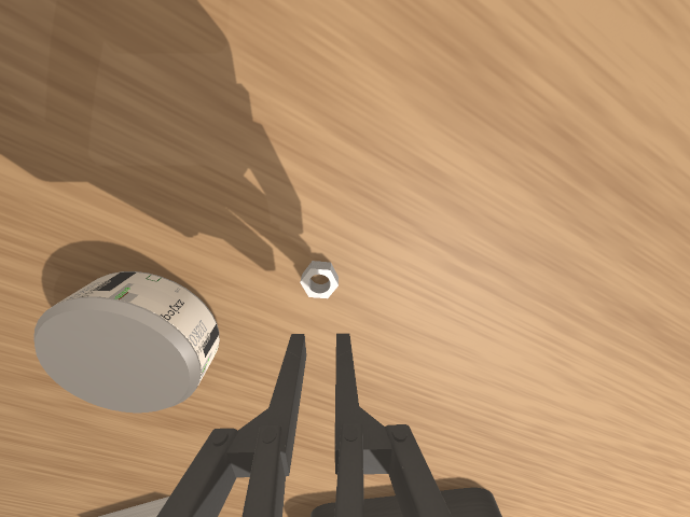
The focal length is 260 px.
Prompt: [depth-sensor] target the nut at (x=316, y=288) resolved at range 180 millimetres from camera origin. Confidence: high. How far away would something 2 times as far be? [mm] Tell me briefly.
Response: That would be 360 millimetres.

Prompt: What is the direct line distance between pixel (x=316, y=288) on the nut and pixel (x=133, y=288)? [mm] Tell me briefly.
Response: The vector from pixel (x=316, y=288) on the nut to pixel (x=133, y=288) has a length of 110 millimetres.

